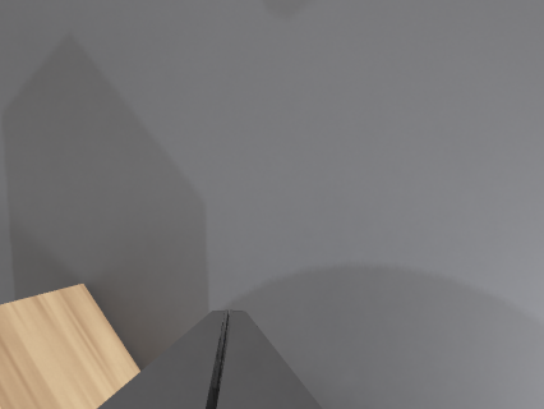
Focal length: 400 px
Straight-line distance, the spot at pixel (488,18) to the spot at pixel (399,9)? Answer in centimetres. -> Roughly 2.7 centimetres in a straight line.
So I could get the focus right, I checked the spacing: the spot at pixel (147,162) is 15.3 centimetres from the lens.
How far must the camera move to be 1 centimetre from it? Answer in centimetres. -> That comes to 14.3 centimetres.
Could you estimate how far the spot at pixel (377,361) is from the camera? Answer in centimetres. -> 12.8 centimetres from the camera.
